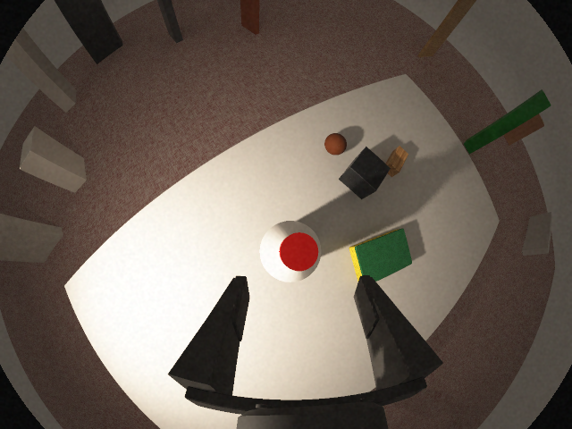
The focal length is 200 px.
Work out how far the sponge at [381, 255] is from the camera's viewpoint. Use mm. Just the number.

317

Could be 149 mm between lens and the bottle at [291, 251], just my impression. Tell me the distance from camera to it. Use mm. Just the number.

152

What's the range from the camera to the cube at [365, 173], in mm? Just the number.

311

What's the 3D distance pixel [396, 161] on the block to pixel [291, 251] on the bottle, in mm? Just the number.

327

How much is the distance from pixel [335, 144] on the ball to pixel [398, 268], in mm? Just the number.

252

